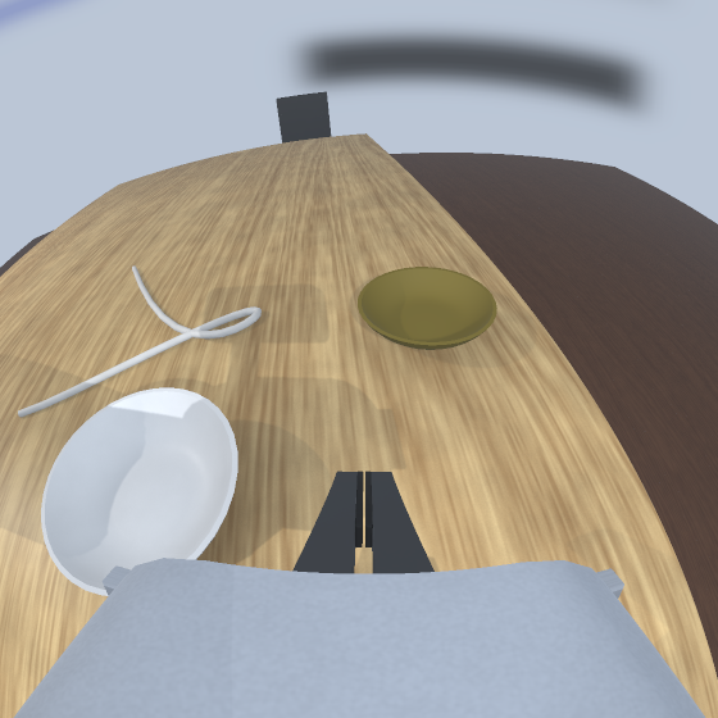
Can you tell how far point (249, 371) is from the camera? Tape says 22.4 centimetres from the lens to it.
22.4 centimetres

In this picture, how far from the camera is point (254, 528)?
14.7 centimetres

